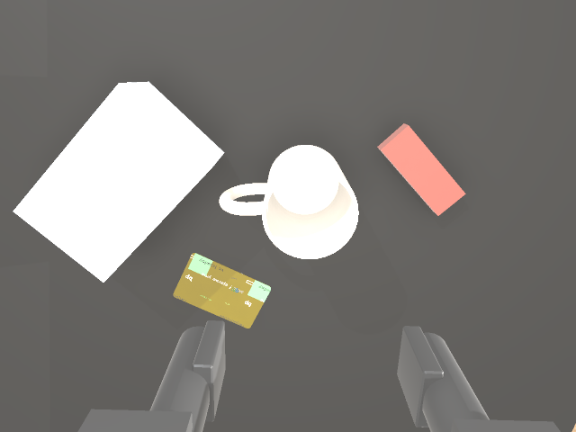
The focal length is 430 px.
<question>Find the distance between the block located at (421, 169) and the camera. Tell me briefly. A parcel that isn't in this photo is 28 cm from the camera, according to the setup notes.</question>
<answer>Looks like 38.1 cm.</answer>
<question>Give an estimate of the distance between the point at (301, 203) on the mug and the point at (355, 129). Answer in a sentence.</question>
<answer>It's about 8.3 cm.</answer>
